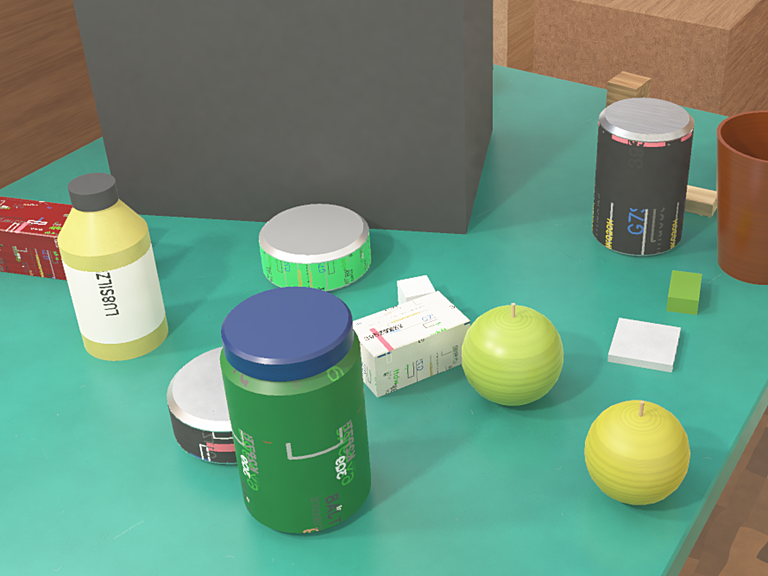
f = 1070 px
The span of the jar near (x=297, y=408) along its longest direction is 140 millimeters.
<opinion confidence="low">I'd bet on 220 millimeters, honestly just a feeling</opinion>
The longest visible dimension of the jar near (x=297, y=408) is 140 millimeters.
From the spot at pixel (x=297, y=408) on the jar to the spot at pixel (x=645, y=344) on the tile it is 288 millimeters.
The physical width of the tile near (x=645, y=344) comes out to 45 millimeters.
